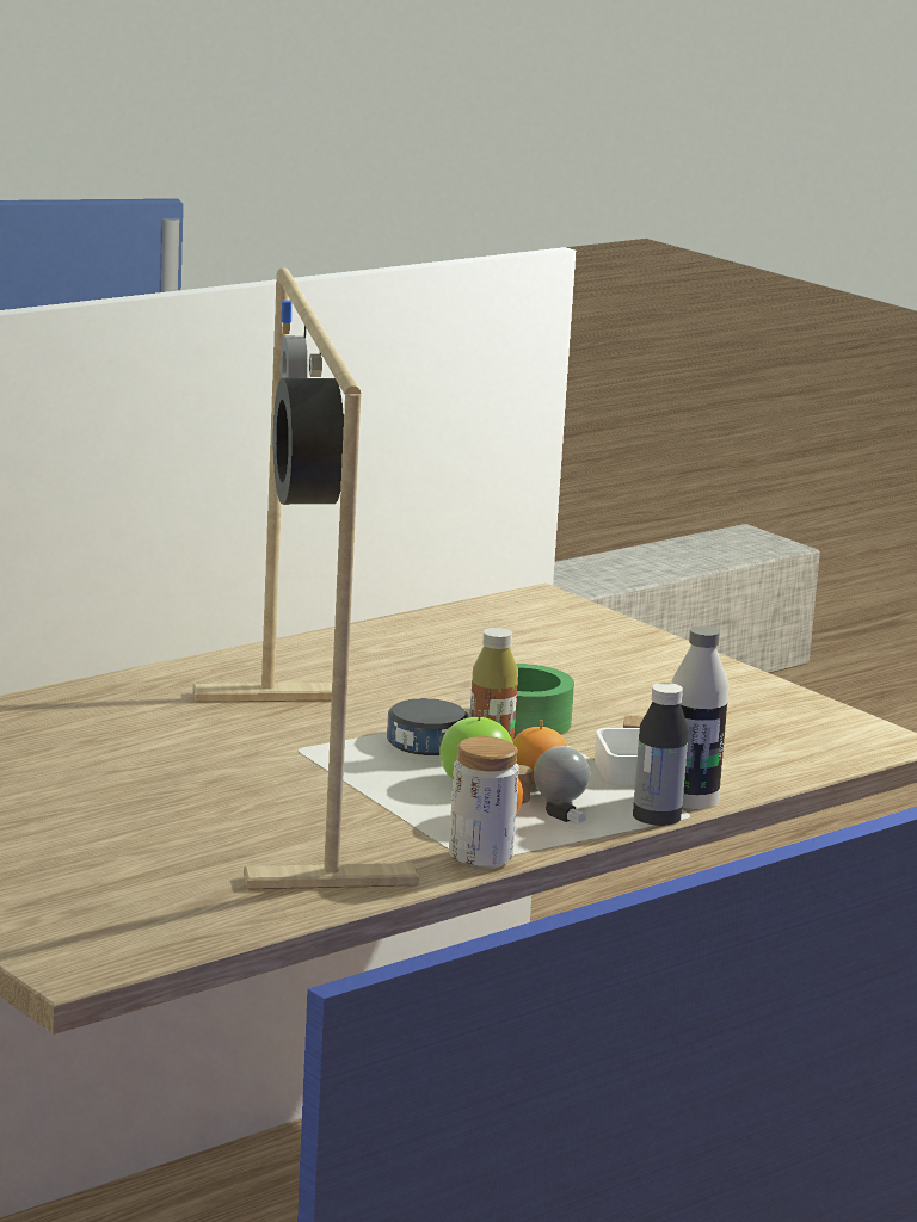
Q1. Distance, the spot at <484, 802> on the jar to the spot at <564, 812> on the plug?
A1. 0.6 feet.

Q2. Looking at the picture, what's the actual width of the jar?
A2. 0.2 feet.

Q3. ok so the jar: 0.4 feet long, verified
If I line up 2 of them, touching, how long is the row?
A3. 0.8 feet.

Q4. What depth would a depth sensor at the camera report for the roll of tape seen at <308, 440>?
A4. 8.5 feet.

